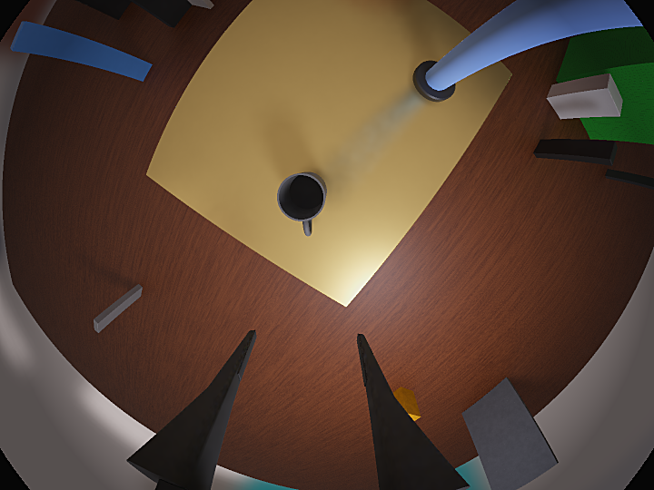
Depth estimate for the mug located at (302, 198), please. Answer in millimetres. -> 461 mm
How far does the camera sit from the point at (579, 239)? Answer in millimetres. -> 1141 mm
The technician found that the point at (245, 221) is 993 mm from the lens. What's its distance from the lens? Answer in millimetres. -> 993 mm
